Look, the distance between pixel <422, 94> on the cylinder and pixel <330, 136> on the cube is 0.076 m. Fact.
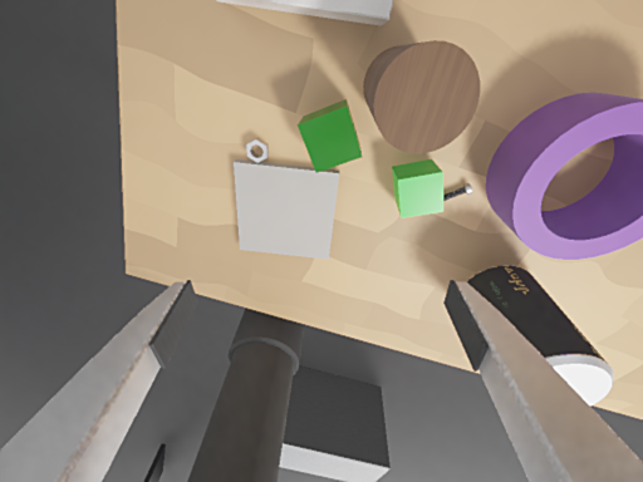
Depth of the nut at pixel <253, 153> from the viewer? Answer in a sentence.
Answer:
The depth at the nut at pixel <253, 153> is 0.242 m.
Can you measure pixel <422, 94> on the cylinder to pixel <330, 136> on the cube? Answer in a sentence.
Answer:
Pixel <422, 94> on the cylinder and pixel <330, 136> on the cube are 0.076 m apart.
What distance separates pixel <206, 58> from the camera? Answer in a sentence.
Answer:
The distance between the lens and pixel <206, 58> is 0.212 m.
